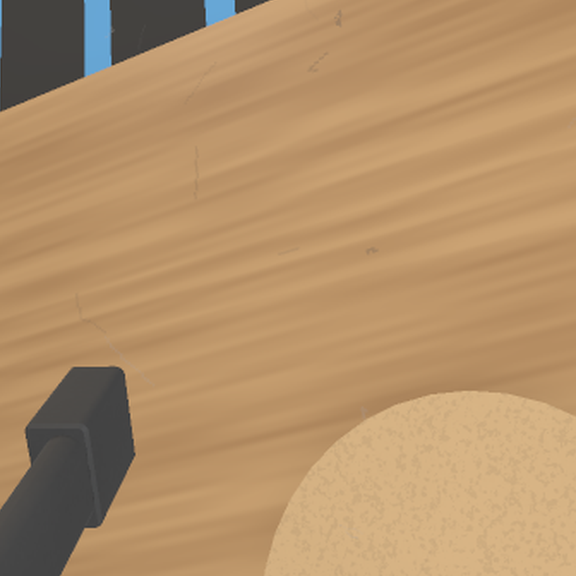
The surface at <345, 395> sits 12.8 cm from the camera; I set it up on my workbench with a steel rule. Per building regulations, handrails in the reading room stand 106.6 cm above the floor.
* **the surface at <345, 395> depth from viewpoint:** 12.8 cm
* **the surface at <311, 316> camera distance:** 13.4 cm
